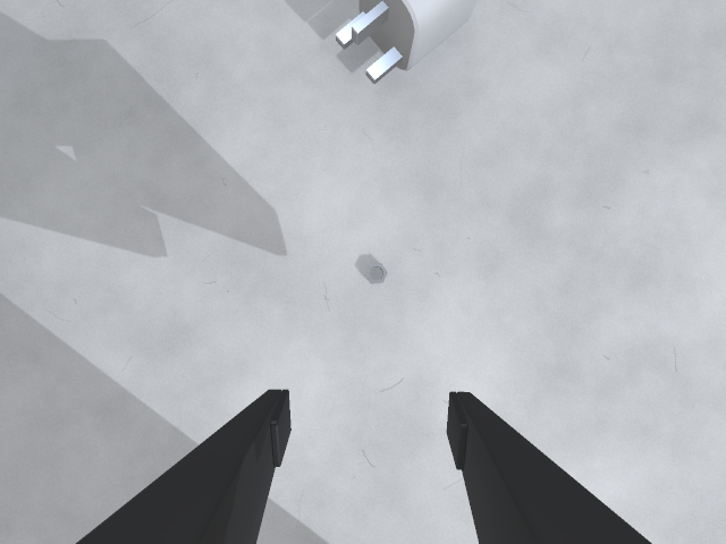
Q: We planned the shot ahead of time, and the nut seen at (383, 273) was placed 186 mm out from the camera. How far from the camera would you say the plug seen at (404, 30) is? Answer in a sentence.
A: The plug seen at (404, 30) is at a depth of 164 mm.
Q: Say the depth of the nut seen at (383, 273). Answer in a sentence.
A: Along the camera's viewing axis, the nut seen at (383, 273) is 186 mm out.
